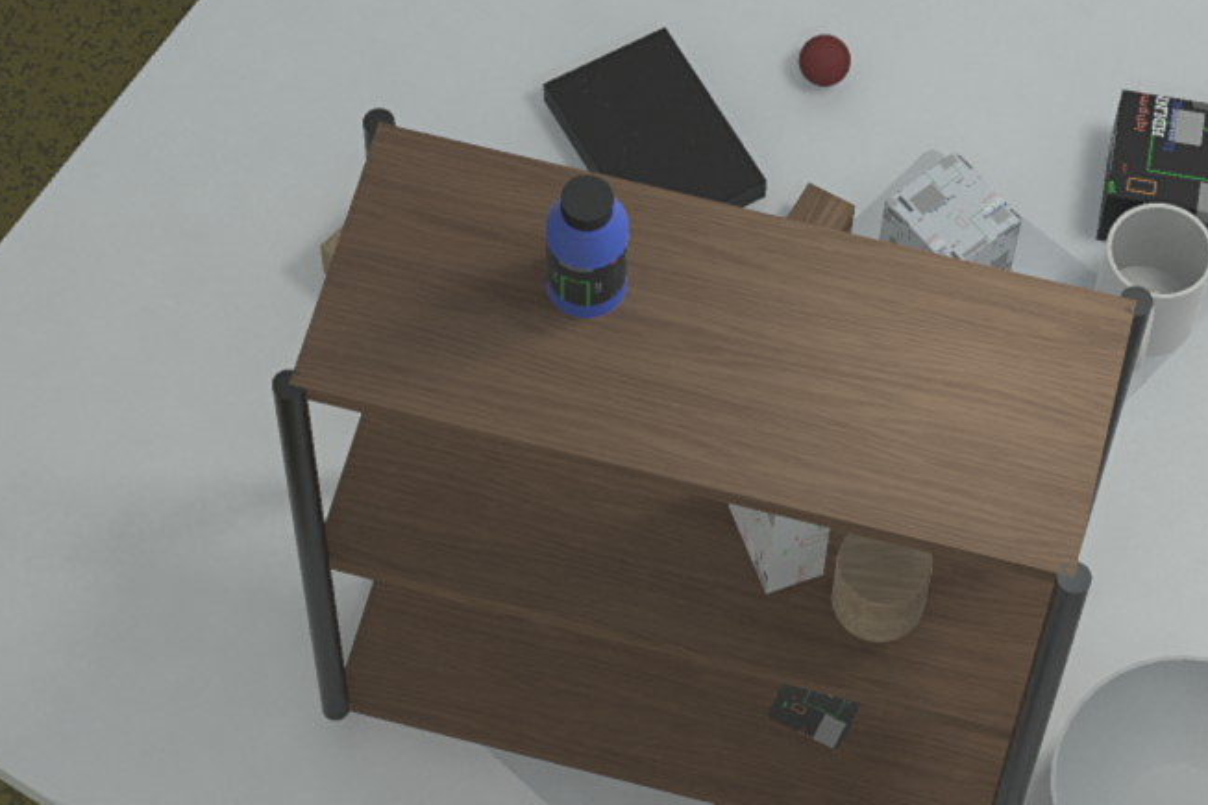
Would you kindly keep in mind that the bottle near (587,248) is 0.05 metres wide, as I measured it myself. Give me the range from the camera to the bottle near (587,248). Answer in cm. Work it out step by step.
Real size ≈ 5.0 cm (from the question)
Endpoints: (546, 246), (626, 246)
Size in pixels = 626 - 546 = 80 px
Focal length ≈ 3730 px
Depth = focal length * real size / size in pixels = 3730 * 5.0 / 80 = 233.1 cm
